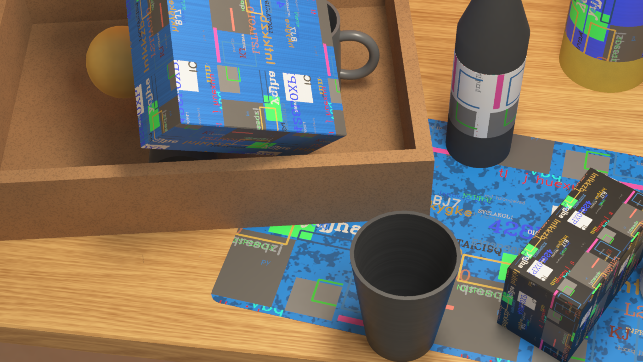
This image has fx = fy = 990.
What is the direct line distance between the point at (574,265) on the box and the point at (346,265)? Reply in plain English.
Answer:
About 7.6 inches.
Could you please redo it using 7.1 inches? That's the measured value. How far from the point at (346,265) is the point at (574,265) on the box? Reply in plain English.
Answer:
I get 7.1 inches.
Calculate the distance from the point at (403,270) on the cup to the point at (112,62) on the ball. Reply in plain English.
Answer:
11.9 inches
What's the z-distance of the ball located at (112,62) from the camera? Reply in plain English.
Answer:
That's 32.4 inches.
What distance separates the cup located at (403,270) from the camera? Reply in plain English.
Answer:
The camera is 28.5 inches from the cup located at (403,270).
